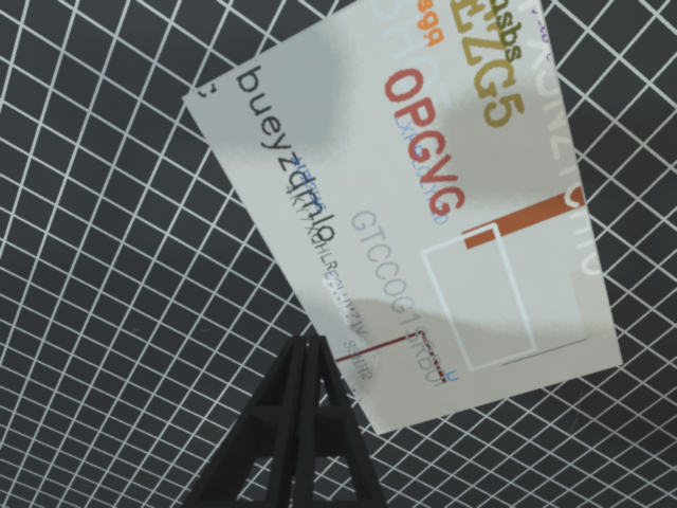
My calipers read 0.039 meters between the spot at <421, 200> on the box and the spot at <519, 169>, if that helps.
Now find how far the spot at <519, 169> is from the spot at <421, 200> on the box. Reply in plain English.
No need to estimate: it's 0.039 meters.
